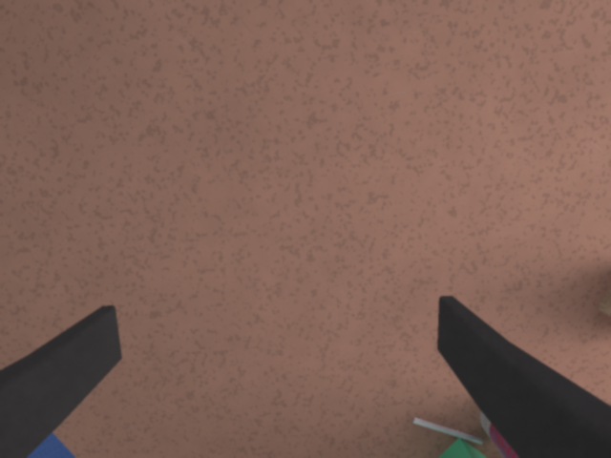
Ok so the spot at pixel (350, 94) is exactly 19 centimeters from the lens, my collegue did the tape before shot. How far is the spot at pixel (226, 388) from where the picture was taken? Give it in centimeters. 22.4
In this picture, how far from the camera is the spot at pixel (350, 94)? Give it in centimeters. 19
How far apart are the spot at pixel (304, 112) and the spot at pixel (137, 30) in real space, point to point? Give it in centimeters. 8.9
